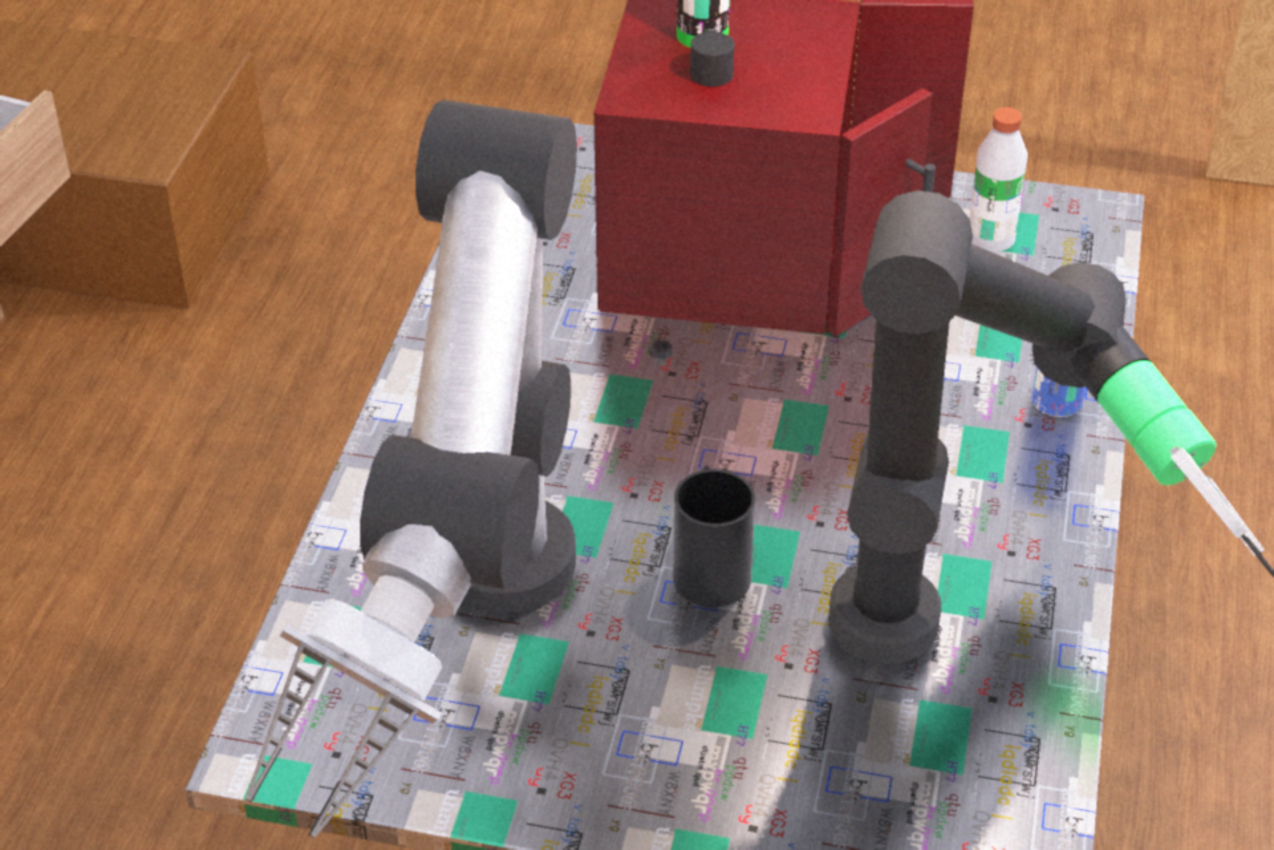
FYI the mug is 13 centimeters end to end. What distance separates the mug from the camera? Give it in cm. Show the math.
Physical span = 13.0 cm (as stated)
Opposite edges: (711, 606), (715, 469)
Apparent span = sqrt((715 - 711)^2 + (606 - 469)^2) = 137 px
Focal length: about 2160 px
Distance = focal length * physical span / apparent span = 2160 * 13.0 / 137 = 205.0 cm
